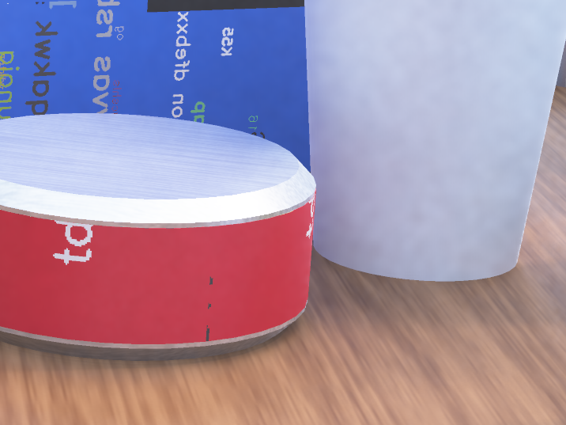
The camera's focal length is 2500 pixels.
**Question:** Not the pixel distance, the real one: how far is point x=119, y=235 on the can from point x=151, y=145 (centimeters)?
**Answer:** 5.2

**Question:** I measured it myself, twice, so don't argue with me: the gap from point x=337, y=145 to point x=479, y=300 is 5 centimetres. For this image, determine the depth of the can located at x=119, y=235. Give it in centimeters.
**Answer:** 50.8

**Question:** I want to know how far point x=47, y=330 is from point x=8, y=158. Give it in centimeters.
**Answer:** 4.2

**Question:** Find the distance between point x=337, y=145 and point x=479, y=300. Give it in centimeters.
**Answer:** 5

